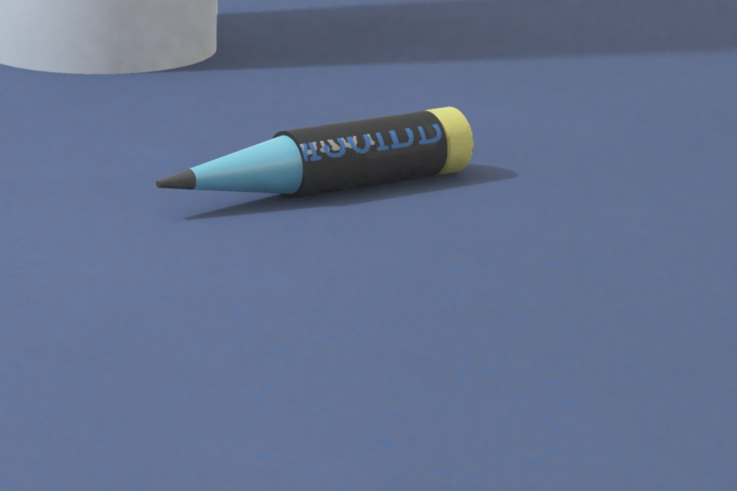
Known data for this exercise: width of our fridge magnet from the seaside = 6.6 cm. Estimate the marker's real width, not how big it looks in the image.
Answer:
1.7 cm.
